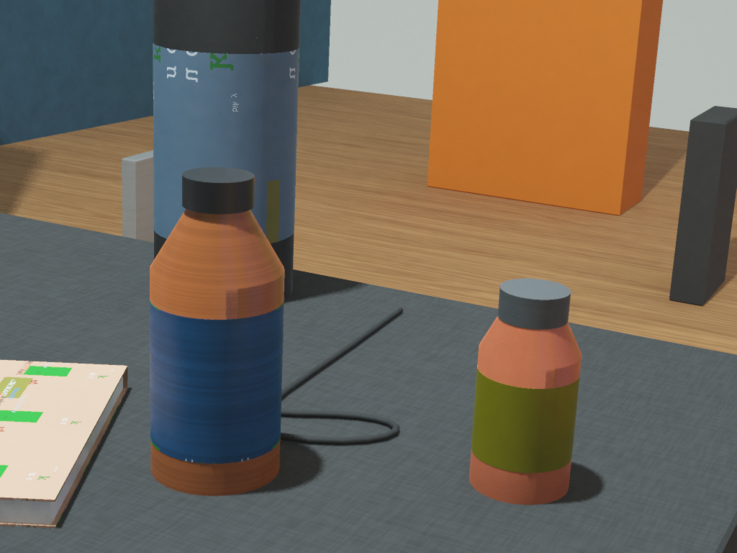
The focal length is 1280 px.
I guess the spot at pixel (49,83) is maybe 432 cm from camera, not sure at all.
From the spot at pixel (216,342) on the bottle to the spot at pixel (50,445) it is 9 cm.
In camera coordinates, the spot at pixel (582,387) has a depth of 68 cm.
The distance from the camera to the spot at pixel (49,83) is 434 cm.
